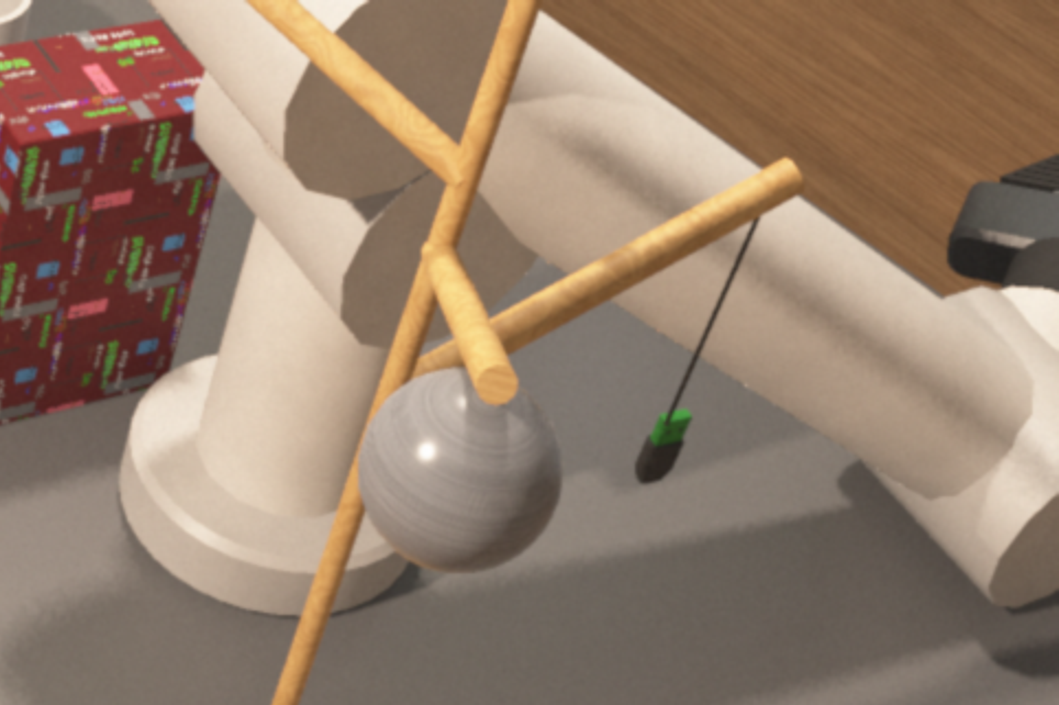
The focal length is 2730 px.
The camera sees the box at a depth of 112.4 centimeters.
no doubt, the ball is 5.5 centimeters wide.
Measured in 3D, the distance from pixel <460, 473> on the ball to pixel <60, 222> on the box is 43.7 centimeters.
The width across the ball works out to 5.5 centimeters.
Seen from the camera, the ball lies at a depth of 71.9 centimeters.
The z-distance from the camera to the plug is 97.1 centimeters.
